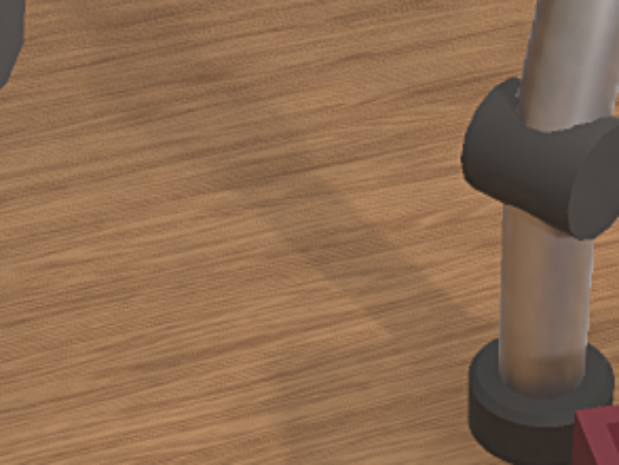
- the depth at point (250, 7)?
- 1118mm
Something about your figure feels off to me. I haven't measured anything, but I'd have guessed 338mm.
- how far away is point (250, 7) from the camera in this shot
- 1118mm
